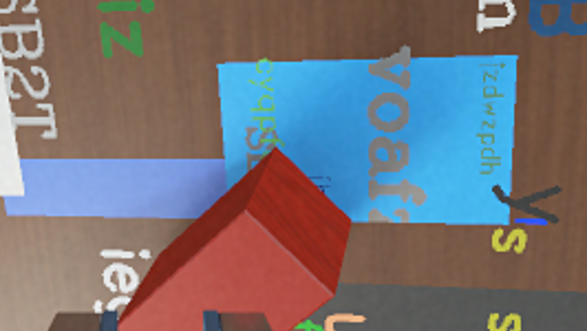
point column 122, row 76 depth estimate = 18.1 cm
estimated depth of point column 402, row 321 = 19.1 cm
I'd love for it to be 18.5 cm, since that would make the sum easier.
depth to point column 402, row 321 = 19.1 cm
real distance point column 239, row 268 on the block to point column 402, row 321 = 4.8 cm
